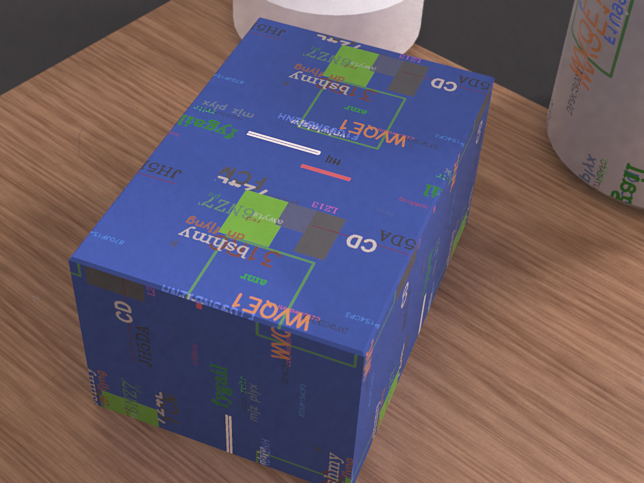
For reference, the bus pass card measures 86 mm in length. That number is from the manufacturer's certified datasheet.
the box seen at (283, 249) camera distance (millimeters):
275
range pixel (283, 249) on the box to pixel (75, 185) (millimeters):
132
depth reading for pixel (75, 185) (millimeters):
381
